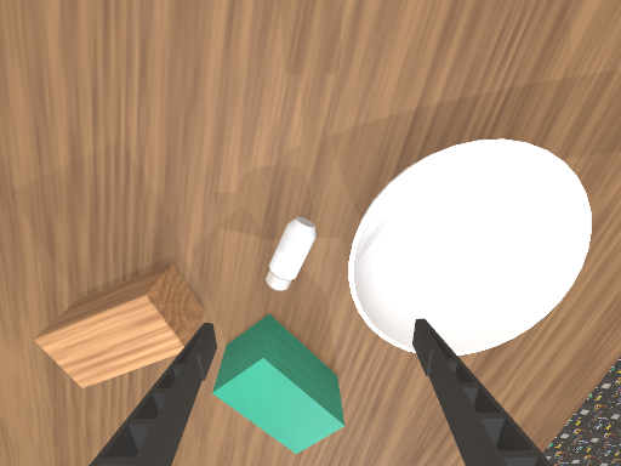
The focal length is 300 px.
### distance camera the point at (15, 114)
7.4 inches

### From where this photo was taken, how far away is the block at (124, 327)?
7.7 inches

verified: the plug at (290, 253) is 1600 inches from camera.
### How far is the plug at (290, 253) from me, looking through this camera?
1600 inches can't be right. It looks like about 8.1 inches.

